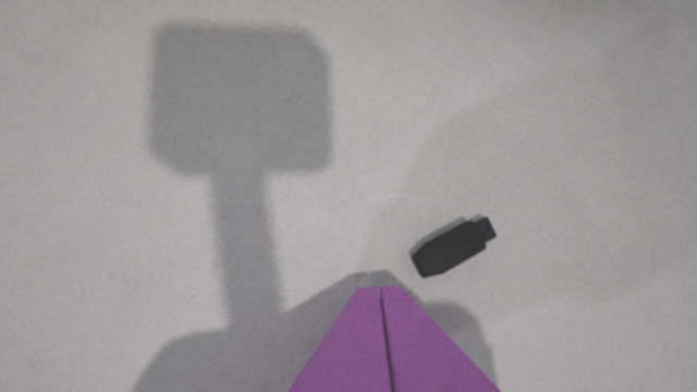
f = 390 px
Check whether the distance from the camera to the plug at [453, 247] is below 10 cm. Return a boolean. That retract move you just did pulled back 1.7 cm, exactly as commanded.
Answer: False
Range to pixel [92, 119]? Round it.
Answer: ~12 cm
